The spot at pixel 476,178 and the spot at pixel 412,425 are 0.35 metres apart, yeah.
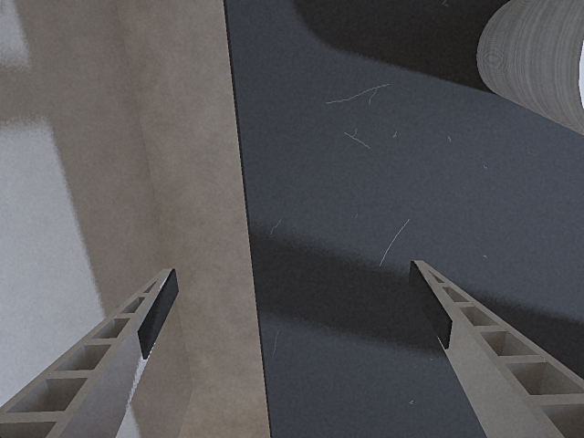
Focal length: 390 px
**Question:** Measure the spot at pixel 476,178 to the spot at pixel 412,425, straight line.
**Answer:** I get 0.35 metres.

